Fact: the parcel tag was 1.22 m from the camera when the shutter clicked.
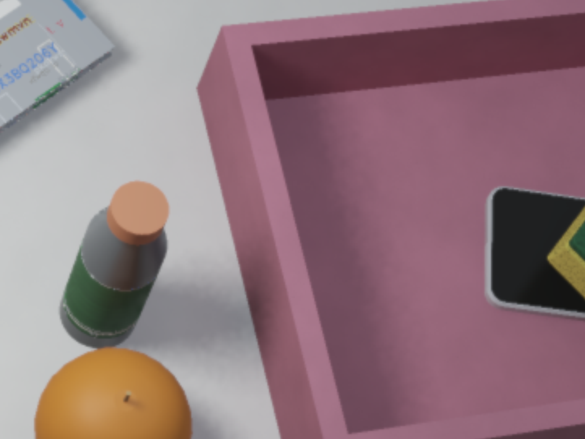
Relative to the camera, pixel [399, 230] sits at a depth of 1.52 m.
